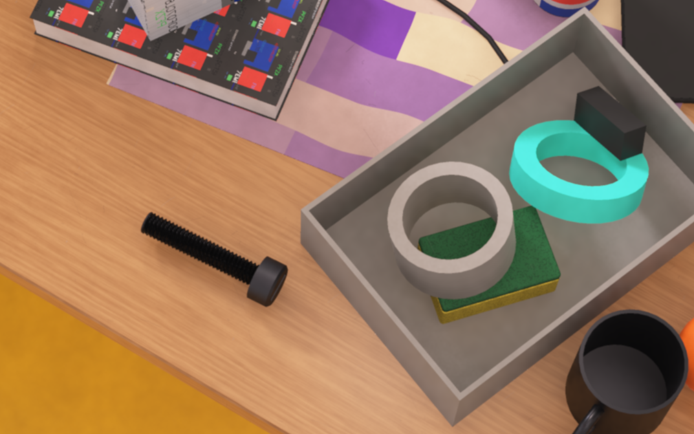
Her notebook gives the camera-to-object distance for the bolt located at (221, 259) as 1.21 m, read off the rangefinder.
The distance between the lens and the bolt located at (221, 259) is 1.21 m.
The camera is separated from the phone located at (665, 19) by 1.29 m.
